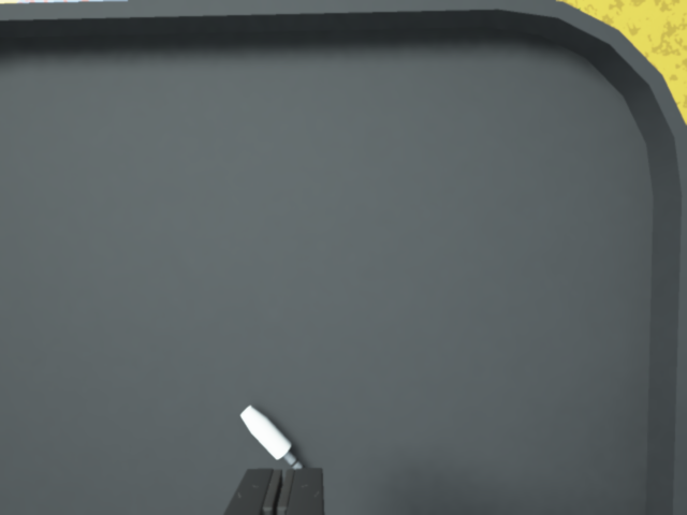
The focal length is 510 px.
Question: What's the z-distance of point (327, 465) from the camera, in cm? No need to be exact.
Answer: around 20 cm

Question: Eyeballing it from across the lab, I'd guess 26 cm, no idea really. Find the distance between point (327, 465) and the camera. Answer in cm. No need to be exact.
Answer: around 20 cm

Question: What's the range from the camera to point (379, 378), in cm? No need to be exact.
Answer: around 19 cm

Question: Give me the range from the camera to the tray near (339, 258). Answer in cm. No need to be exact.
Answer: around 19 cm

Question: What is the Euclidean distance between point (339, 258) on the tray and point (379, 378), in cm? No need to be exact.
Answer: around 5 cm

